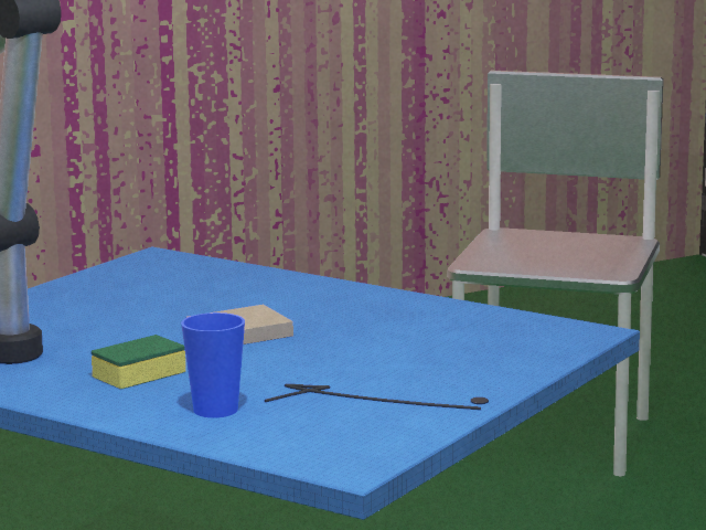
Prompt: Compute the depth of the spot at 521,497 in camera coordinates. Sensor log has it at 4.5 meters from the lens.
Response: 4.5 meters

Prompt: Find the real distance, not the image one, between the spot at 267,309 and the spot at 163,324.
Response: about 0.16 meters

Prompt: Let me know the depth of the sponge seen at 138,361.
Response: about 2.49 meters

